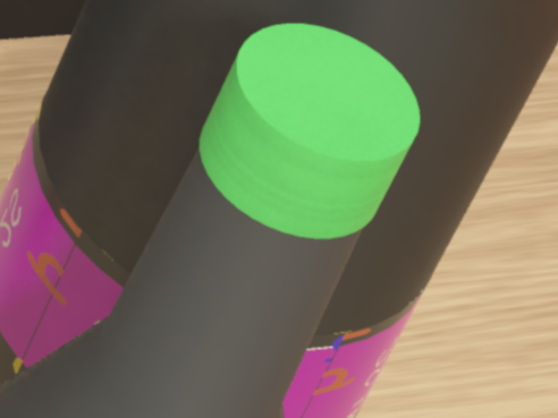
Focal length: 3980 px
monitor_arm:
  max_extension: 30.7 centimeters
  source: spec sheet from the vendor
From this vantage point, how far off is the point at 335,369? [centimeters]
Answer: 80.5 centimeters
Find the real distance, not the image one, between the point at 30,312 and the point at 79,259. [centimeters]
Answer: 2.2 centimeters
